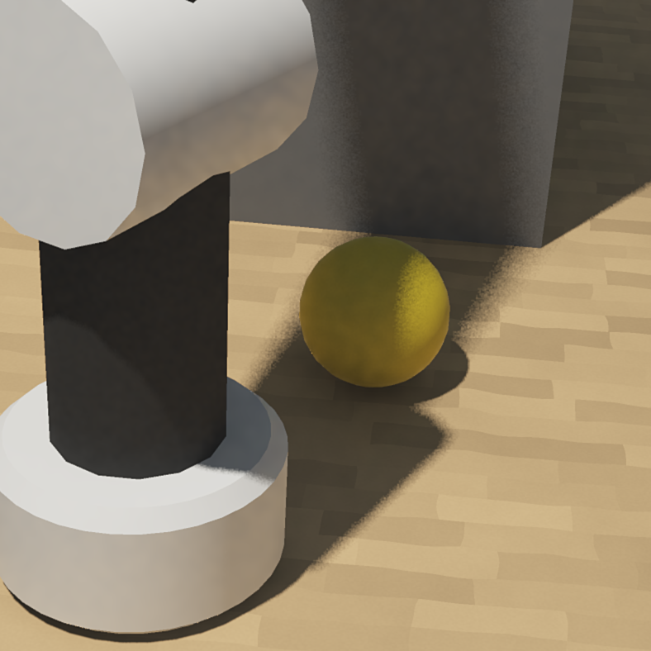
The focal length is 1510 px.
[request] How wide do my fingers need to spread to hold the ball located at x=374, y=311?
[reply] 0.041 m
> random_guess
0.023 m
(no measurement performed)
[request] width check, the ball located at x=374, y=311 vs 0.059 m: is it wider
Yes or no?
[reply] no
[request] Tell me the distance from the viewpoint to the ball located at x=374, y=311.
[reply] 0.407 m
